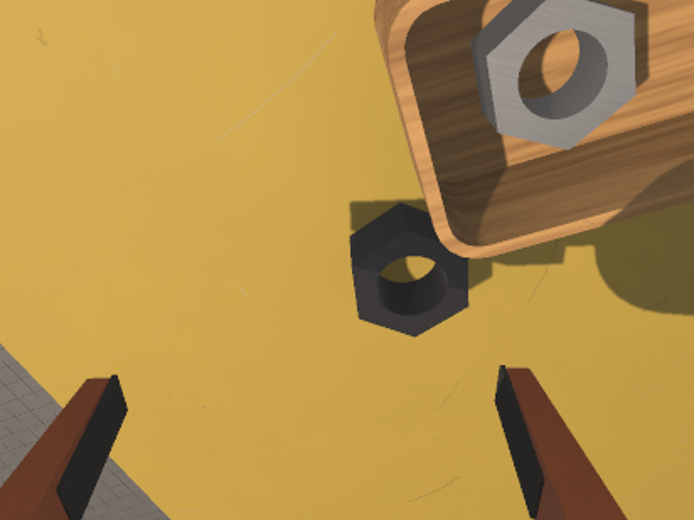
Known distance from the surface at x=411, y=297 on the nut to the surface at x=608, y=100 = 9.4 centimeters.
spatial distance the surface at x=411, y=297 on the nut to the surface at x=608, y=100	9.4 centimeters
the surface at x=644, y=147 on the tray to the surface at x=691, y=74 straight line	2.9 centimeters
